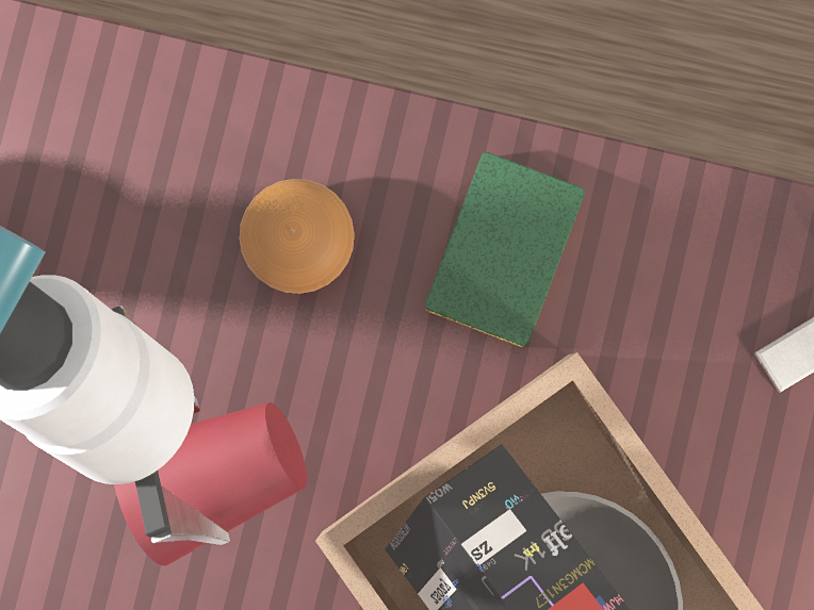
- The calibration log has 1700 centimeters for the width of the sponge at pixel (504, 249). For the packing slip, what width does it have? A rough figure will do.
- About 7 centimeters, going by the photo. Is 1700 centimeters a typo?
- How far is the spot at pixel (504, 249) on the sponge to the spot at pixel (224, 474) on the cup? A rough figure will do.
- approximately 28 centimeters
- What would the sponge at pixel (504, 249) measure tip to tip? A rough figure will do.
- approximately 11 centimeters
